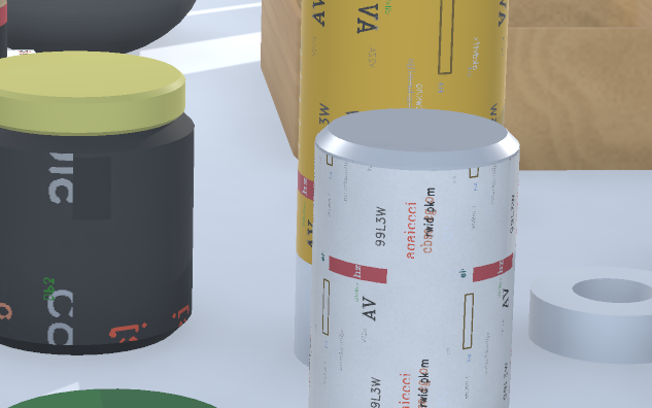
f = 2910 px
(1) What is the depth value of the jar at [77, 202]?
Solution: 42.2 inches
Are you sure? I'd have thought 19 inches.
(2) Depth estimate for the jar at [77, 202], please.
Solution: 42.2 inches
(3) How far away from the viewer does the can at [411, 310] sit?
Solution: 36.3 inches
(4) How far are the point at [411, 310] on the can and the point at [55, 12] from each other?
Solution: 25.5 inches
